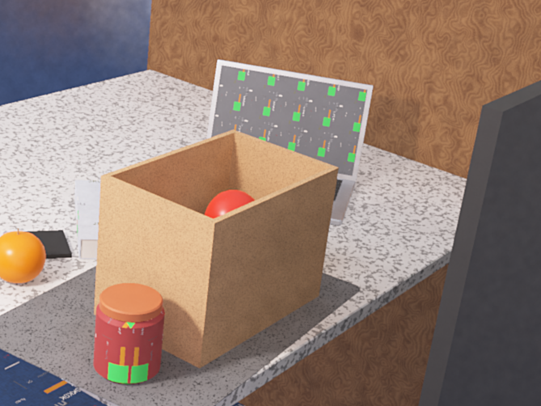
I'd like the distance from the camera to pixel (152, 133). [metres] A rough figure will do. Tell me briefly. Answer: Close to 2.2 m.
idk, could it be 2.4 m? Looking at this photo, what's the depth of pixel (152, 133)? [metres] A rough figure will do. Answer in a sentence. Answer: It's about 2.2 m away.
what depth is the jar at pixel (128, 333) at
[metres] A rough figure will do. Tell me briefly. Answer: 1.3 m, roughly.
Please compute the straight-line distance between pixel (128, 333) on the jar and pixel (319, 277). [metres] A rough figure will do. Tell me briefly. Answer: Roughly 0.4 m in a straight line.
